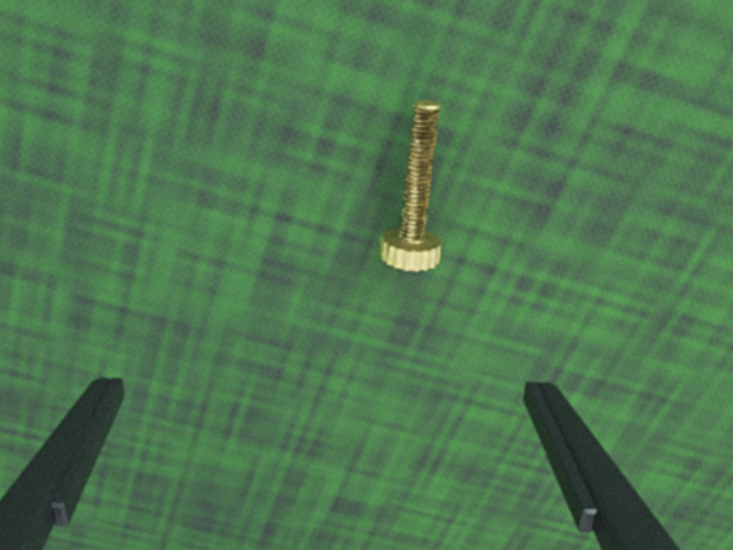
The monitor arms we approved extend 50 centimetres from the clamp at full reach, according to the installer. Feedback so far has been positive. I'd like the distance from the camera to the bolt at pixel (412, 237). 20.9 centimetres
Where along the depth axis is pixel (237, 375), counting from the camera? 24.8 centimetres
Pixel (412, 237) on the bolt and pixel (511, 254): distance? 4 centimetres
